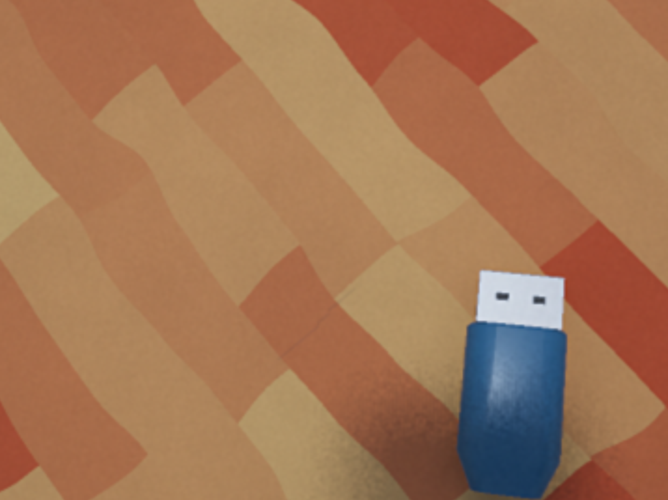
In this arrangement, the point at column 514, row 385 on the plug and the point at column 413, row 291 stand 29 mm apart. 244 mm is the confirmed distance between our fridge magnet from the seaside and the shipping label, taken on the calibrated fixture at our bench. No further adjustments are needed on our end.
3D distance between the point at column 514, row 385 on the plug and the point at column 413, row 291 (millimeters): 29
